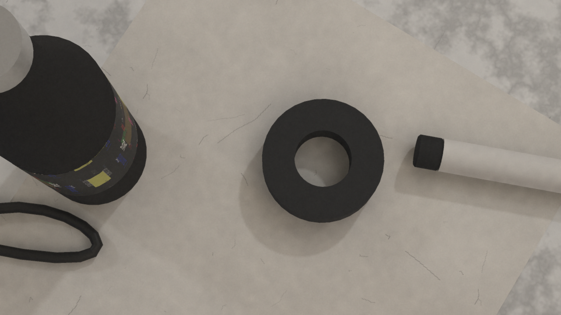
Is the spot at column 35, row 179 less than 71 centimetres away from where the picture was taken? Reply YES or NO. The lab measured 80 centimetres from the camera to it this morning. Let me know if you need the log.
NO

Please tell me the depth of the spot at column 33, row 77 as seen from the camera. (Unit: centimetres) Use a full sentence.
The spot at column 33, row 77 has a depth from the camera of 53 centimetres.

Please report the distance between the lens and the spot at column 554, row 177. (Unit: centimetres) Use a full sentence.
The spot at column 554, row 177 is at a depth of 78 centimetres.

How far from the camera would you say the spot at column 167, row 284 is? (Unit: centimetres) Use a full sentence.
Along the camera's viewing axis, the spot at column 167, row 284 is 79 centimetres out.

